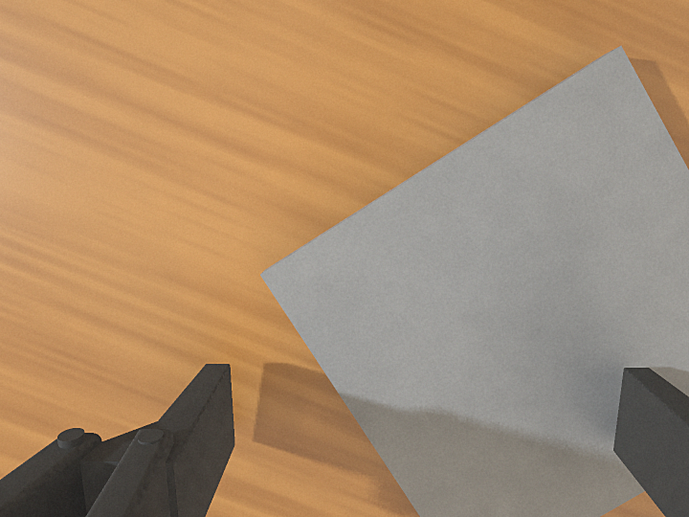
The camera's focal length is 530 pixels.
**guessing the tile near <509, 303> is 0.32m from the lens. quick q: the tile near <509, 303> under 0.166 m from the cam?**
yes

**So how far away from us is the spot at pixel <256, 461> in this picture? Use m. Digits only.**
0.149

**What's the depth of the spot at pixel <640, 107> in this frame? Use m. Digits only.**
0.129

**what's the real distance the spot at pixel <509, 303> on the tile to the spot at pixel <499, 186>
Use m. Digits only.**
0.03

